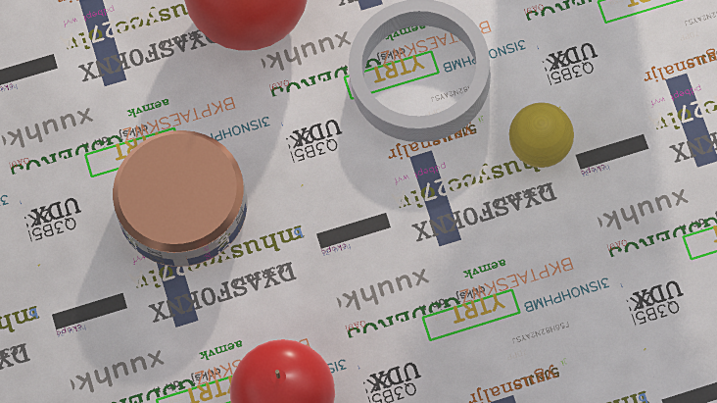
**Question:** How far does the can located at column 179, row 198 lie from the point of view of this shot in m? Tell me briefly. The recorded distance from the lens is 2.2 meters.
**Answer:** The can located at column 179, row 198 has a depth from the camera of 2.2 meters.

